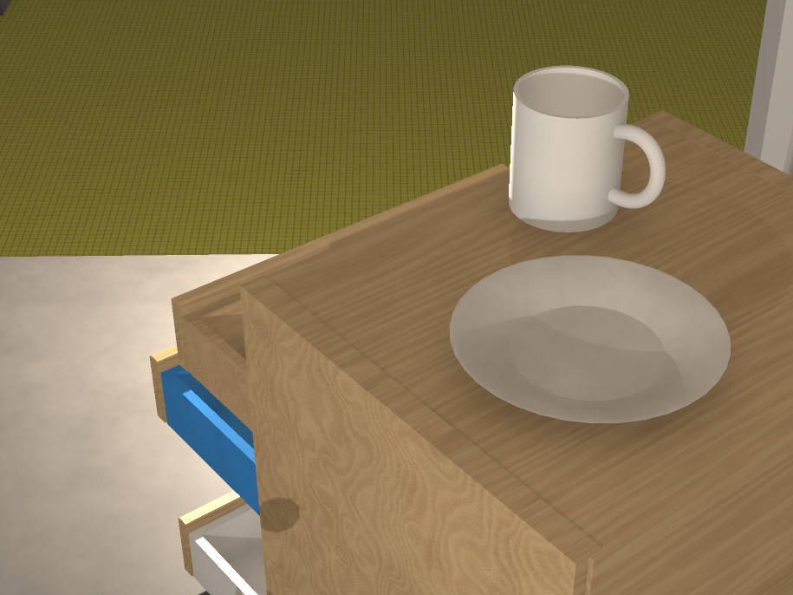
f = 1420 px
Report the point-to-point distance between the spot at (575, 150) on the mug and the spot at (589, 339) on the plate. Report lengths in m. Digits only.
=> 0.136
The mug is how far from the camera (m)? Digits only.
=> 0.908
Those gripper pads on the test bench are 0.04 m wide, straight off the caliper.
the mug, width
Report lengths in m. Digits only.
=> 0.099
